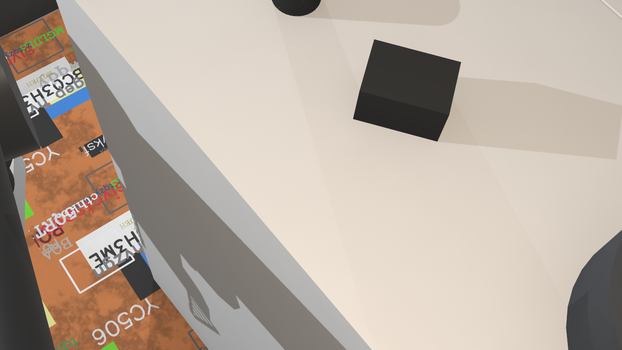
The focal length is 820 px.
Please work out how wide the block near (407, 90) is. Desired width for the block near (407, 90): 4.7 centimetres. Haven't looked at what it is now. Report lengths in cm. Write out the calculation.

Distance ~ 37.1 cm
Opposite edges: (363, 79), (451, 102)
Span in pixels = sqrt((451 - 363)**2 + (102 - 79)**2) = 91 px
Real span = distance * span in pixels / focal length = 37.1 * 91 / 820 = 4.1 cm
